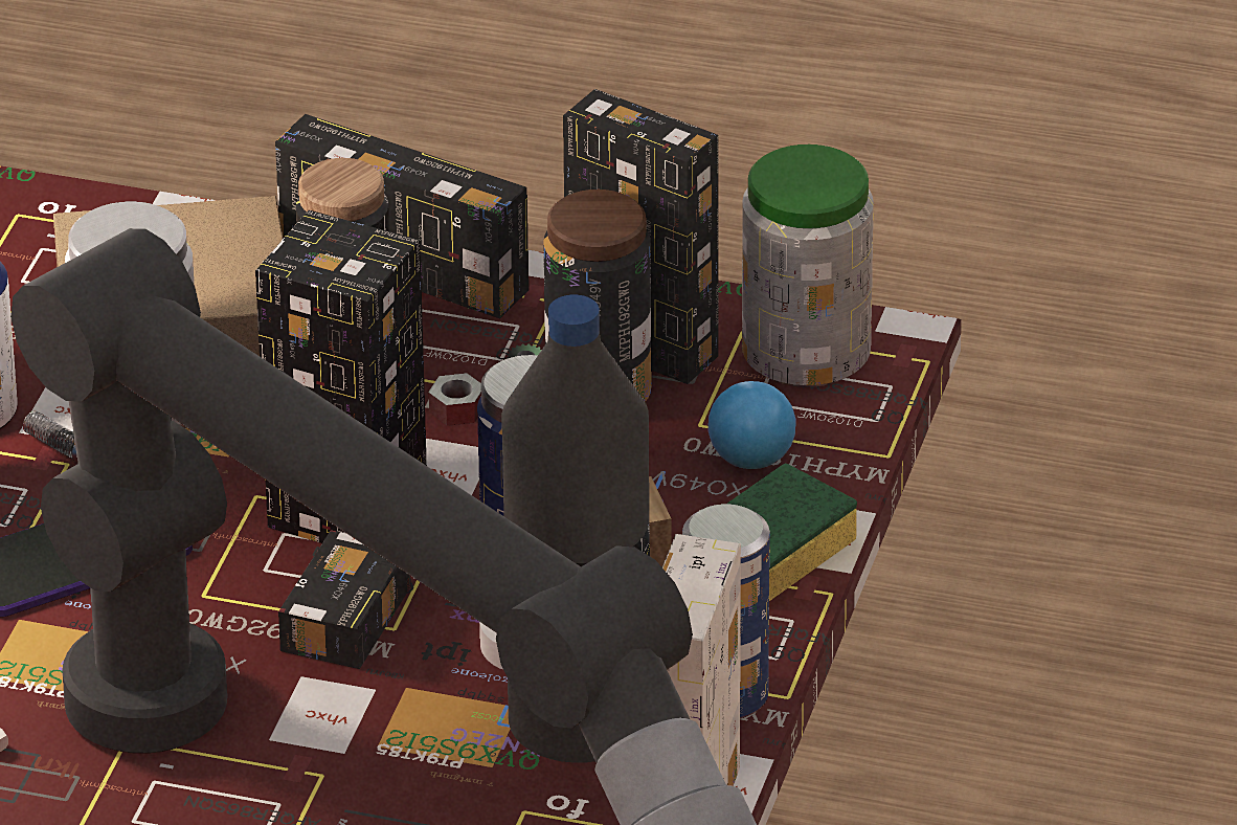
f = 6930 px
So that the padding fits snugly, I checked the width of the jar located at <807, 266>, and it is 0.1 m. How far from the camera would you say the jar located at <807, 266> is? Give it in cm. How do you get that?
True span ~ 10.0 cm (as stated)
Endpoints: (742, 265), (872, 265)
Span in pixels = 872 - 742 = 130 px
Depth = focal length * true span / span in pixels = 6930 * 10.0 / 130 = 533.1 cm
